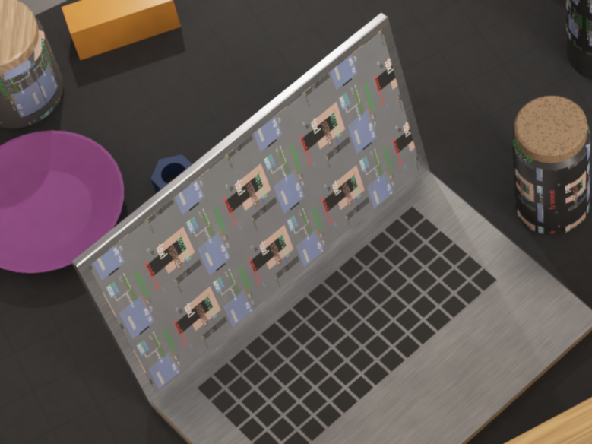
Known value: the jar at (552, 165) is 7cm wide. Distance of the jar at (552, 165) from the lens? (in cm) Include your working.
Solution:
Physical span ≈ 7.0 cm (your figure)
Opposite edges: (514, 165), (589, 165)
Span in the image = 589 − 514 = 75 px
Focal length ≈ 1960 px
Distance from the camera = focal length × physical span / span in the image = 1960 × 7.0 / 75 = 182.9 cm
